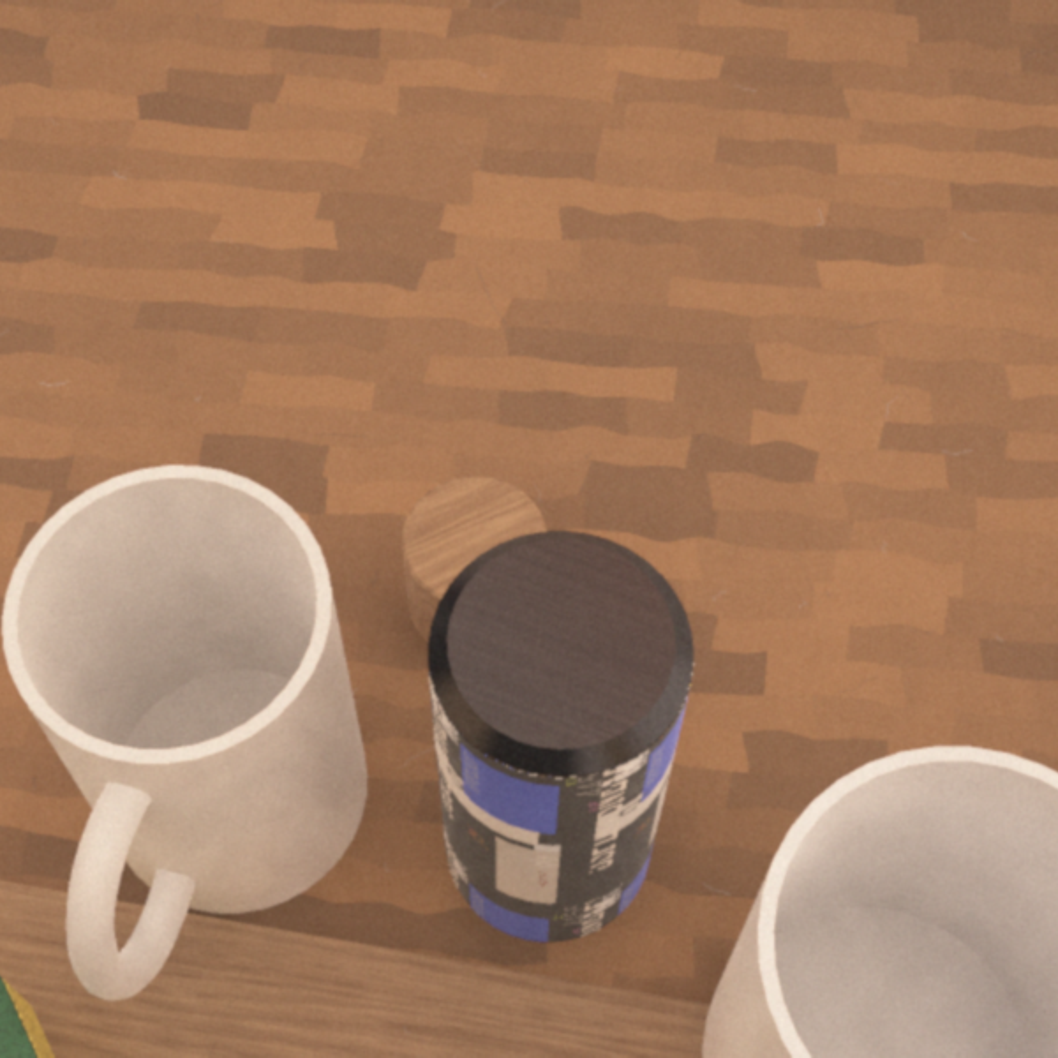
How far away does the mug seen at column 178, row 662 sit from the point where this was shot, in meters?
0.485m
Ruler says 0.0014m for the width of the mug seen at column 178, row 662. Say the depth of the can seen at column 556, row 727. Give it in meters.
0.354m
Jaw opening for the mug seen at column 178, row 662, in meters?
About 0.067m, going by the photo. Is 0.0014m a typo?
